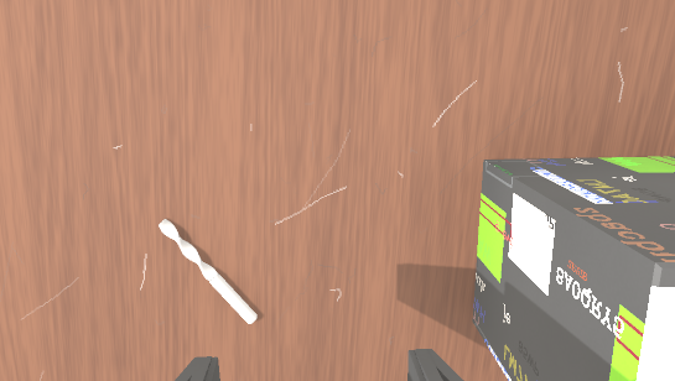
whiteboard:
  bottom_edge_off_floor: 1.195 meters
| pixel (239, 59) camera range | 0.161 meters |
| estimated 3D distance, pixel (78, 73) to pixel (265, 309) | 0.119 meters |
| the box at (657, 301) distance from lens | 0.095 meters |
